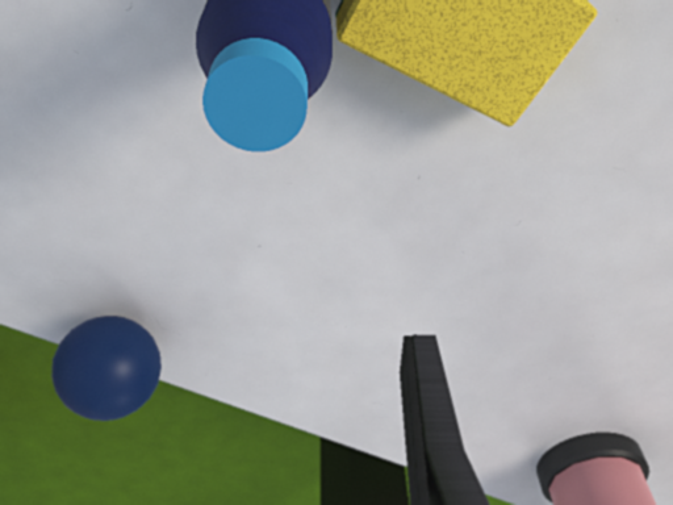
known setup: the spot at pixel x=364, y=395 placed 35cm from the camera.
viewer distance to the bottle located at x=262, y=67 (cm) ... 12.6
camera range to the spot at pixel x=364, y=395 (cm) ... 35
